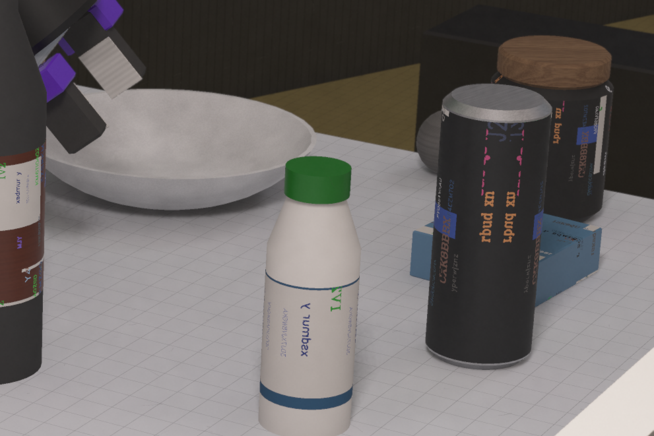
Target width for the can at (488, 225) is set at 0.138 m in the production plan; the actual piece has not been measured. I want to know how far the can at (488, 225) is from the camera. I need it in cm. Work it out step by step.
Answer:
Actual size ≈ 5.3 cm
Edges: (433, 222), (541, 231)
Size in pixels = √((541 - 433)² + (231 - 222)²) = 108 px
Focal length ≈ 2650 px
Depth = focal length · actual size / size in pixels = 2650 · 5.3 / 108 = 130.0 cm
